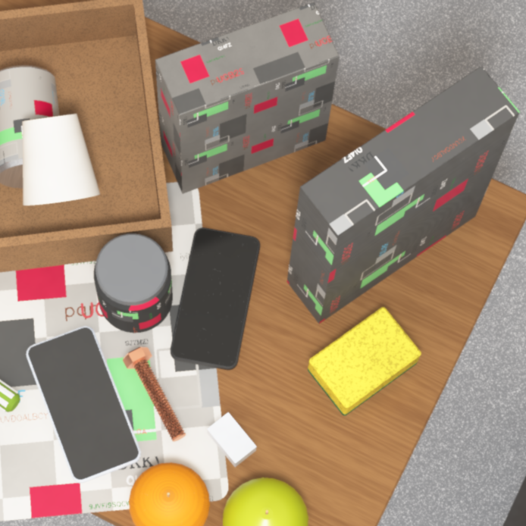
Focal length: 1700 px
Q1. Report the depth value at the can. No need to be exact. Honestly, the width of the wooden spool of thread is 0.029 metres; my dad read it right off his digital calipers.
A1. 1.7 metres

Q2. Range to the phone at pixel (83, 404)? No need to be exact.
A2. 1.7 metres

